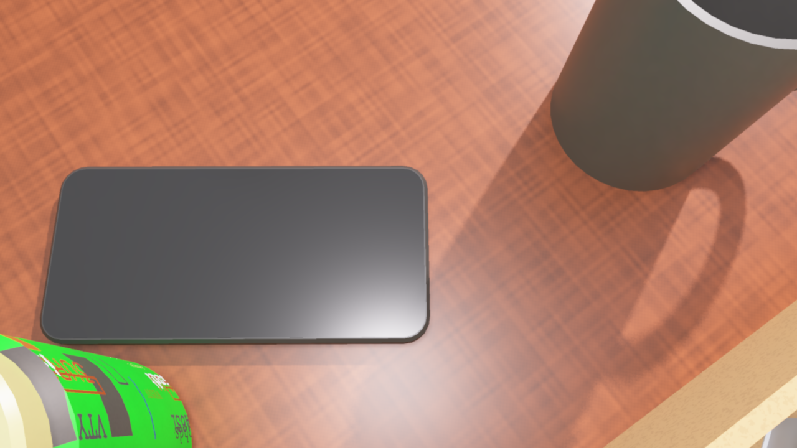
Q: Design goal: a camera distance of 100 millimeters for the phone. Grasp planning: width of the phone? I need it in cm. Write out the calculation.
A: Distance: about 25.9 cm
Endpoints: (234, 166), (235, 344)
Size in the image = sqrt((235 - 234)^2 + (344 - 166)^2) = 178 px
Focal length: about 640 px
Physical size = distance * size in the image / focal length = 25.9 * 178 / 640 = 7.2 cm
